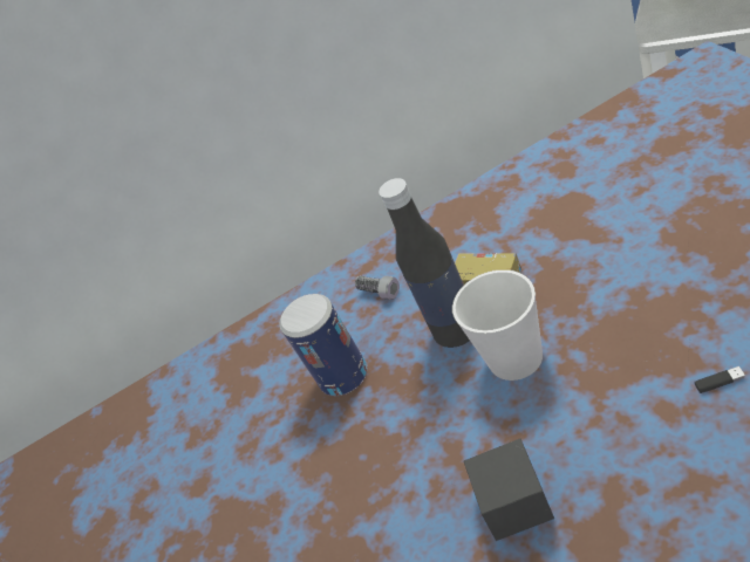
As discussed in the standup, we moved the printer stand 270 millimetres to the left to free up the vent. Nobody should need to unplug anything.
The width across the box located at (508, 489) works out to 59 millimetres.
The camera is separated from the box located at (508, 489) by 734 millimetres.
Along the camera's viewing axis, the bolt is 1039 millimetres out.
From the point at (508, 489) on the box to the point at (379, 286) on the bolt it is 378 millimetres.
